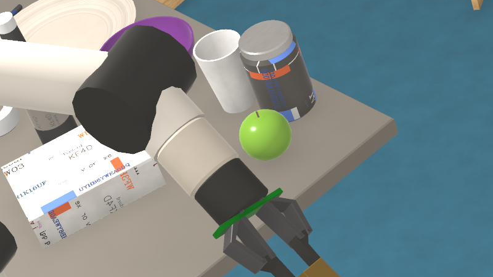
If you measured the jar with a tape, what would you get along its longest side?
about 0.15 m

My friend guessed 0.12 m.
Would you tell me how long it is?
about 0.15 m

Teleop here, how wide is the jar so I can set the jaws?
about 0.08 m

